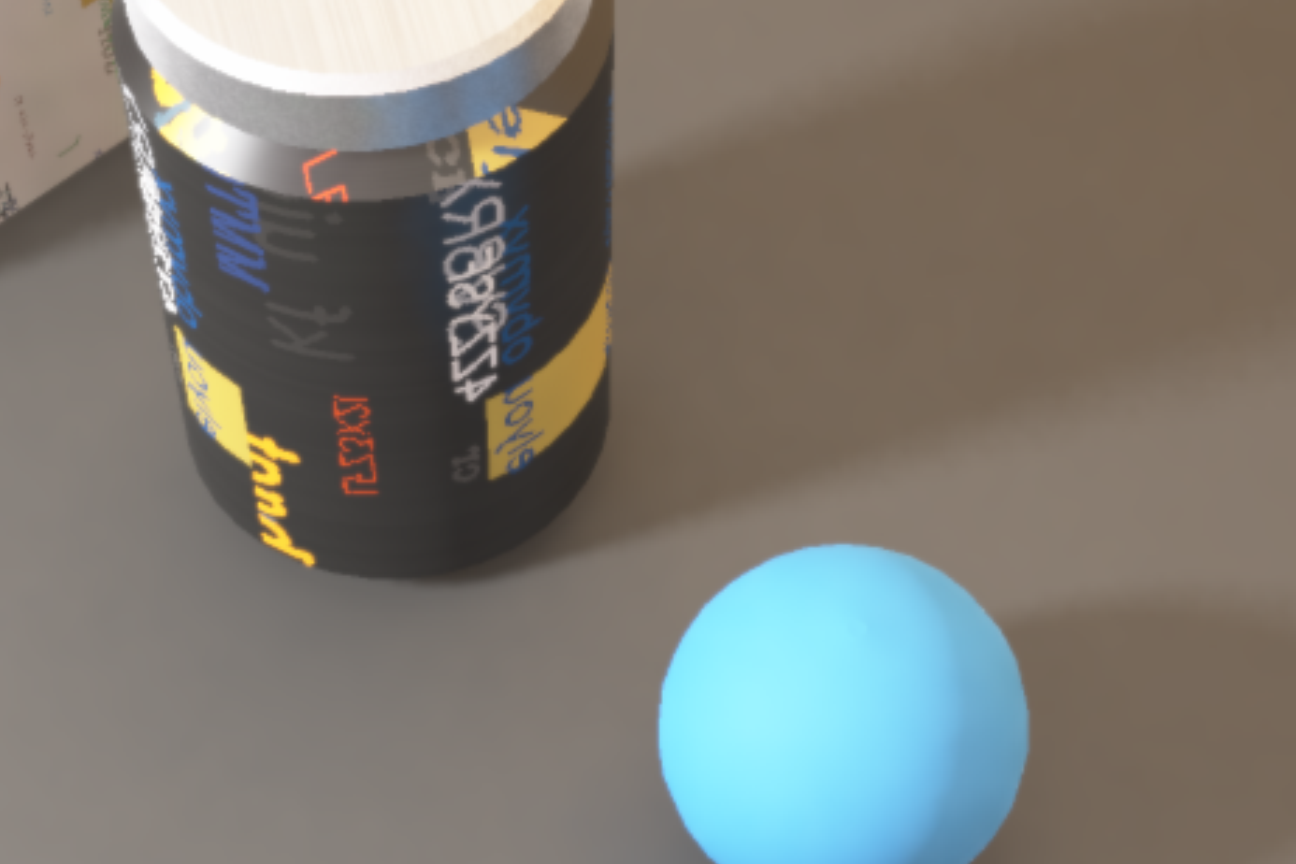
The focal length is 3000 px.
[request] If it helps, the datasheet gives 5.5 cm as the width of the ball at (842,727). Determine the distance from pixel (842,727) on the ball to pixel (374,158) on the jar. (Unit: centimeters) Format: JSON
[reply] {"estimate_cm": 10.5}
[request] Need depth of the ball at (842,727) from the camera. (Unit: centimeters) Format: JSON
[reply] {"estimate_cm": 43.4}
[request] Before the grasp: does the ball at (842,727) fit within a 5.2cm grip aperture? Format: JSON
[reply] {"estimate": false}
